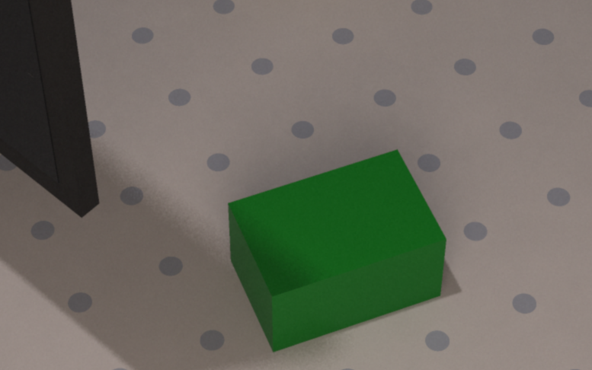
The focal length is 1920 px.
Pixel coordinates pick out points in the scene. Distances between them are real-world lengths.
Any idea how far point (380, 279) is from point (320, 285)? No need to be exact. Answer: 1 inch
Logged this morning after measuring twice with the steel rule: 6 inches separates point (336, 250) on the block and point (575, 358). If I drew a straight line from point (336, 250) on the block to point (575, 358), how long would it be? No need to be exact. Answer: 6 inches
